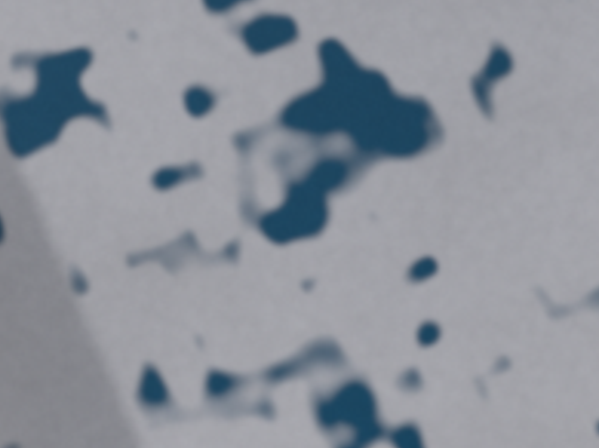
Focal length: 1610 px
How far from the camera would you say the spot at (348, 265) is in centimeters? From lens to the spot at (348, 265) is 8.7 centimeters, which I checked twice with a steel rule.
8.7 centimeters.
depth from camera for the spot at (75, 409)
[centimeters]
8.8 centimeters.
